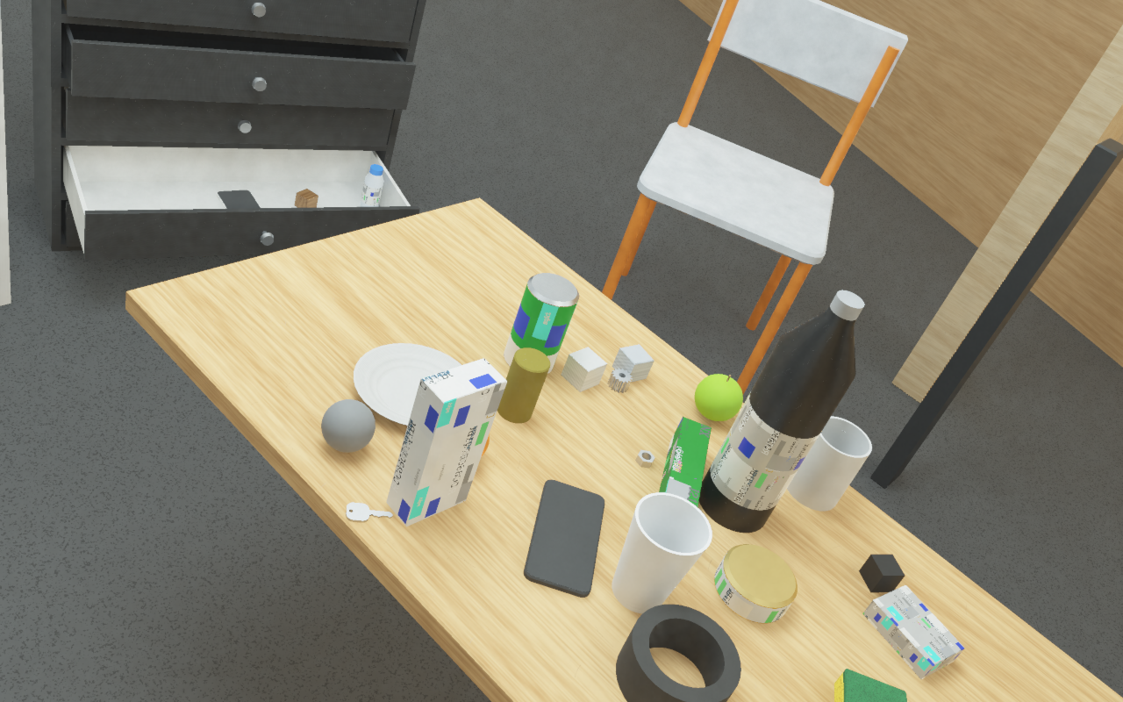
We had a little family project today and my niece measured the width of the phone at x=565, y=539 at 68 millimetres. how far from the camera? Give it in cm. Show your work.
True span = 6.8 cm (as stated)
Opposite edges: (533, 530), (597, 545)
Apparent span = √((597 − 533)² + (545 − 530)²) = 66 px
Focal length ≈ 1020 px
Distance from the camera = focal length × true span / apparent span = 1020 × 6.8 / 66 = 105.1 cm
